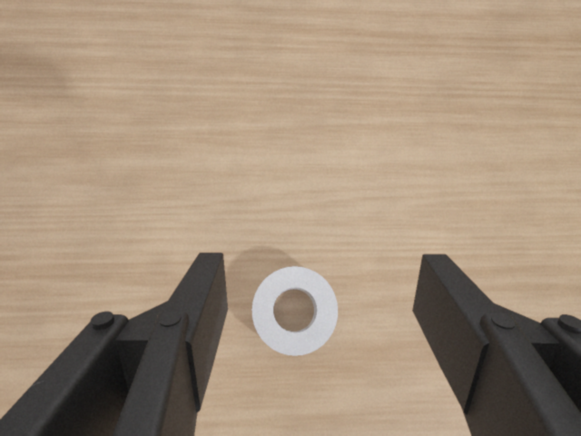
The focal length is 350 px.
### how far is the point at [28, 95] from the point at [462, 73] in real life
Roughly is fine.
Approx. 0.4 m.

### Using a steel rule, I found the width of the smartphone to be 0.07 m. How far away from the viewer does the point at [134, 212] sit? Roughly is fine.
Approx. 0.28 m.

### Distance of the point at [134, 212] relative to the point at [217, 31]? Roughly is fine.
Approx. 0.19 m.

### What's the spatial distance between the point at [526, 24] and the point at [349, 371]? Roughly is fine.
Approx. 0.39 m.

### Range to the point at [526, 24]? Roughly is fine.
Approx. 0.36 m.

